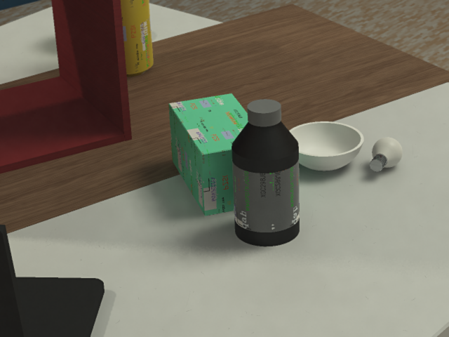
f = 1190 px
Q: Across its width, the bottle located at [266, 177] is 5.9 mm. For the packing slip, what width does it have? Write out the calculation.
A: 5.9 mm can't be right, so I'll go by the picture.
Depth ~ 106.8 cm
Edge pixels: (232, 173), (298, 172)
Apparent size = sqrt((298 - 232)**2 + (173 - 172)**2) = 66 px
True size = depth * apparent size / focal length = 106.8 * 66 / 1190 = 5.9 cm
